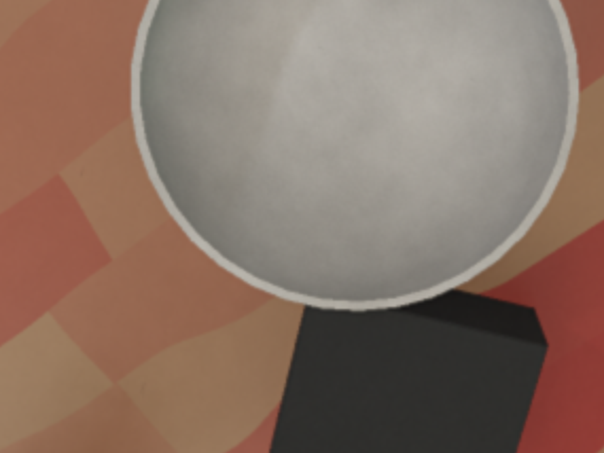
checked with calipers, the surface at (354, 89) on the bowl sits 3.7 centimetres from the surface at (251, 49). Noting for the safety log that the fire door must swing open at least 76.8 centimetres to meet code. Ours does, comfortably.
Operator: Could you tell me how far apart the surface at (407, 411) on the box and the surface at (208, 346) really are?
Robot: 7.9 centimetres.
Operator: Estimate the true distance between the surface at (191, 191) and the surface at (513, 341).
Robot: 11.3 centimetres.
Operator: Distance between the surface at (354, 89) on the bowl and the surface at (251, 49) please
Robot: 3.7 centimetres.
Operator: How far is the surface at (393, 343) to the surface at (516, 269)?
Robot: 5.7 centimetres.
